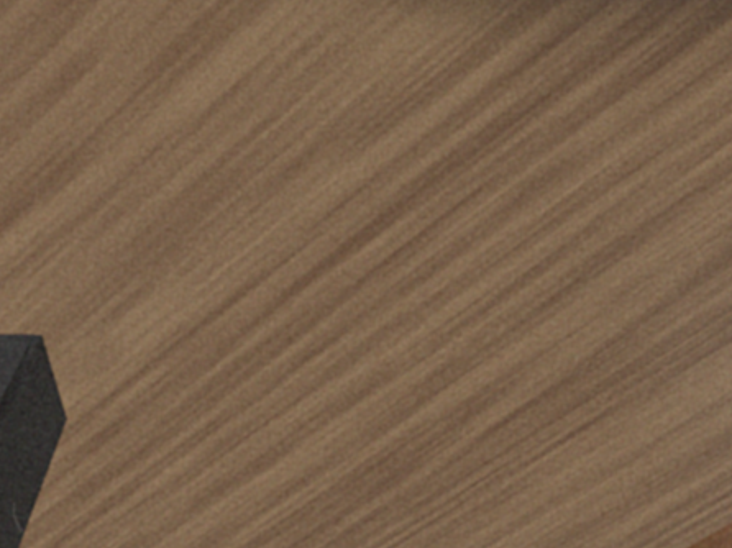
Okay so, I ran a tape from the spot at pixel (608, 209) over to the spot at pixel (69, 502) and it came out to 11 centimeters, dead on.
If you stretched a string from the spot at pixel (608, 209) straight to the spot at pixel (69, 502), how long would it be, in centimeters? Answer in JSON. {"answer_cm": 11}
